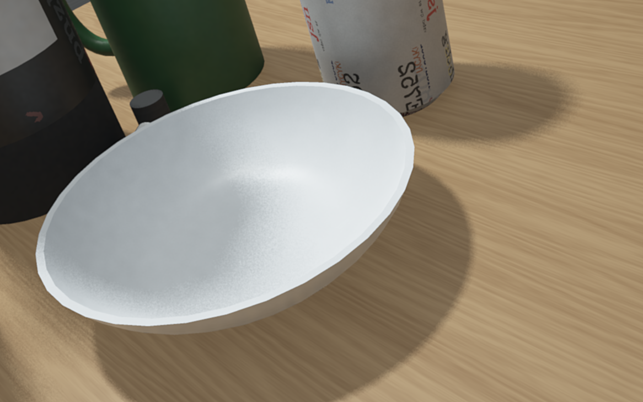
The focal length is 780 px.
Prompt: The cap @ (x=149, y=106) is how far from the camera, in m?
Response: 0.398

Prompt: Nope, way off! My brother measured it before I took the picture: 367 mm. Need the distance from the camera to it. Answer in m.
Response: 0.367

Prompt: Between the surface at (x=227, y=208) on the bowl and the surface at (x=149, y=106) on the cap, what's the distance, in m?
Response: 0.089

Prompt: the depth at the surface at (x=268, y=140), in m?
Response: 0.319

